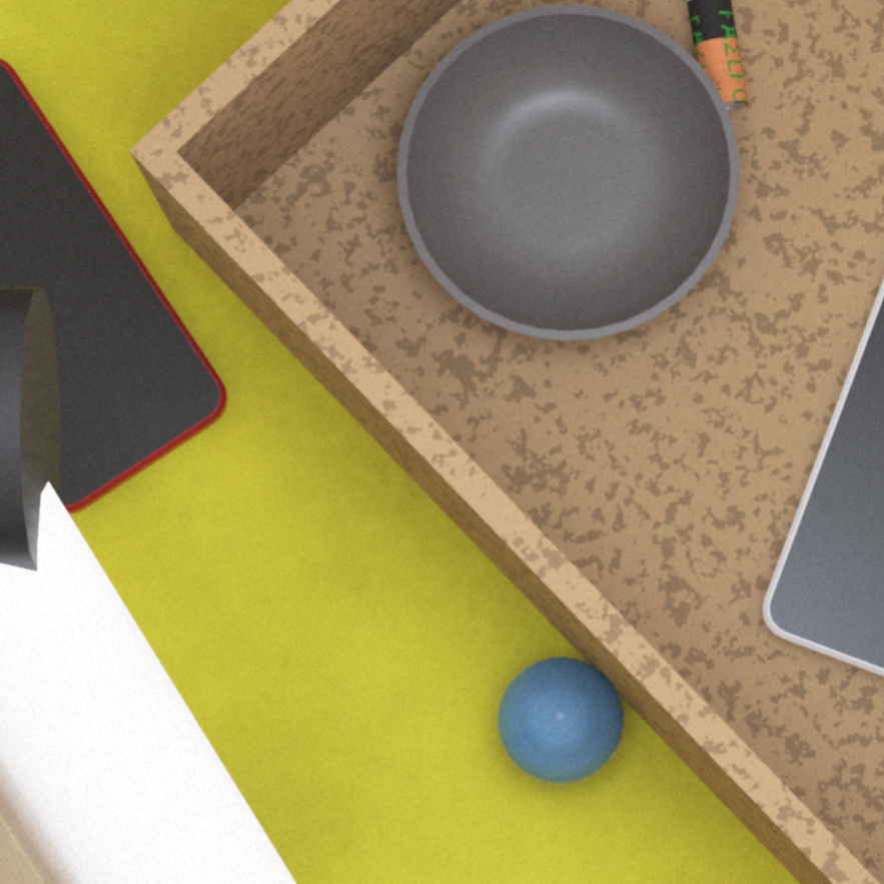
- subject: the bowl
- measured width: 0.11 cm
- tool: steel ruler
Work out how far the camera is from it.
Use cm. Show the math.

0.11 cm can't be right, so I'll go by the picture.
Actual size ≈ 10.8 cm
Endpoints: (448, 291), (687, 53)
Size in the image = √((687 − 448)² + (291 − 53)²) = 337 px
Focal length ≈ 3990 px
Distance = focal length × actual size ÷ size in the image = 3990 × 10.8 ÷ 337 = 127.9 cm
